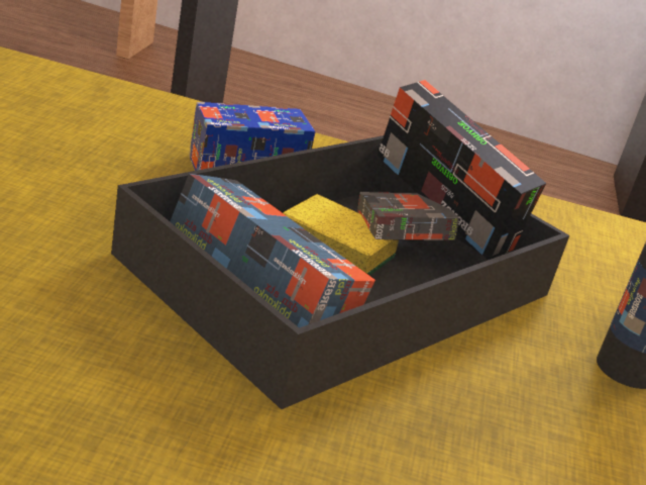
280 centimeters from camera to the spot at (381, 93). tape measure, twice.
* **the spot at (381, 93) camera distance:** 280 centimeters
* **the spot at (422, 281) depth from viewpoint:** 72 centimeters
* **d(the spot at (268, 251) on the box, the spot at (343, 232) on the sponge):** 13 centimeters
